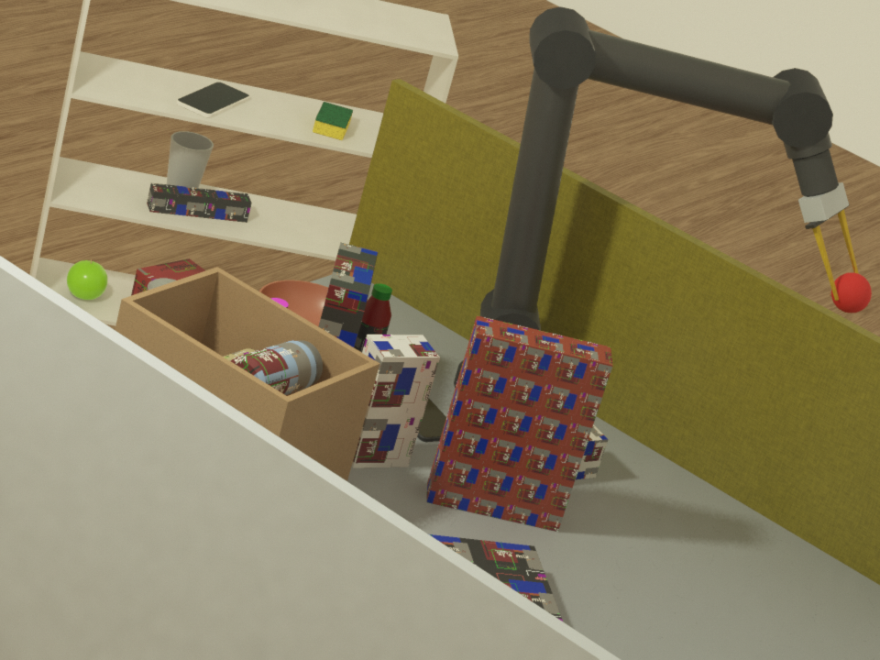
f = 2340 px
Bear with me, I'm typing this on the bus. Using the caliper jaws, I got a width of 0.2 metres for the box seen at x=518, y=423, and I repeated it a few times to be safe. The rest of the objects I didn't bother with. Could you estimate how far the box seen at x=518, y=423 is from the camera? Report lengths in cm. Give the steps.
True span = 20.0 cm (from the question)
Opposite edges: (450, 404), (586, 444)
Span in the image = √((586 - 450)² + (444 - 404)²) = 142 px
Distance = focal length · true span / span in the image = 2340 · 20.0 / 142 = 329.6 cm
